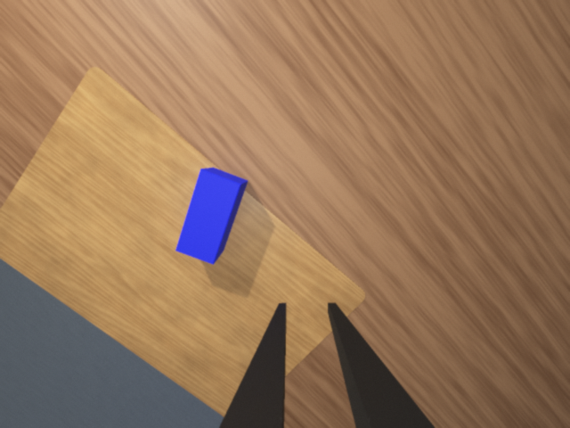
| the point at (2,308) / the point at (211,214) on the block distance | 1456 millimeters |
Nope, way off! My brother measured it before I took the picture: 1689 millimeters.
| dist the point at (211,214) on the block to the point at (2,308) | 1689 millimeters |
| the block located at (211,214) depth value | 341 millimeters |
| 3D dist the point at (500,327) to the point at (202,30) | 628 millimeters |
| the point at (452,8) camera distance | 338 millimeters |
